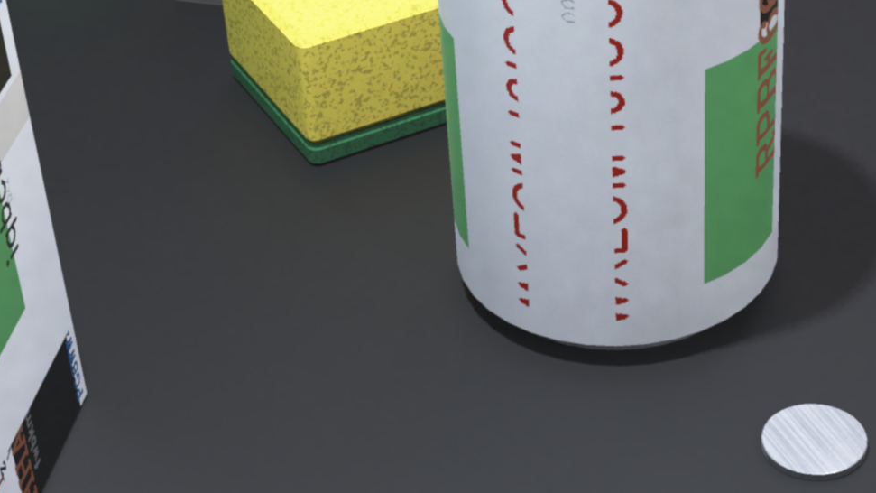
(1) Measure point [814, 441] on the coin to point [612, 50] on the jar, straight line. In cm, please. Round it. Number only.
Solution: 9
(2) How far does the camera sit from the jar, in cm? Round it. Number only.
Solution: 41
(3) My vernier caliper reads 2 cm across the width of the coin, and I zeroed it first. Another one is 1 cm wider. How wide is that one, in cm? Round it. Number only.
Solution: 3
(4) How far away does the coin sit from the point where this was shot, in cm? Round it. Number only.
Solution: 39
